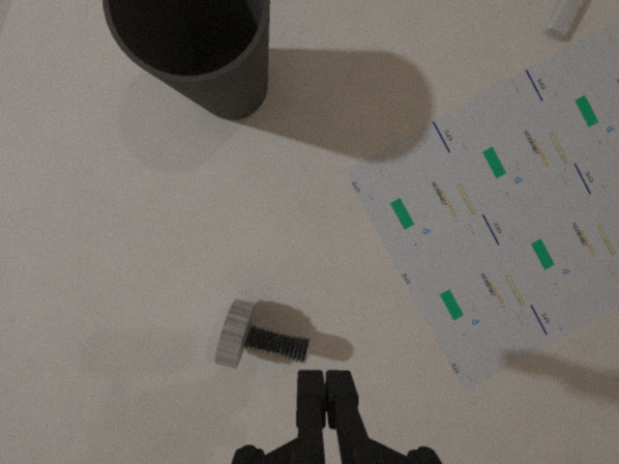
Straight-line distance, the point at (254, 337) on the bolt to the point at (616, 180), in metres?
0.319
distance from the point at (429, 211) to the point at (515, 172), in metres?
0.078
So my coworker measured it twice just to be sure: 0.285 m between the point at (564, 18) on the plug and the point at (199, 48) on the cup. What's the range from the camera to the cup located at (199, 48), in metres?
0.243
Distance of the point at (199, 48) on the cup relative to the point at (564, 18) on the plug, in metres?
0.285
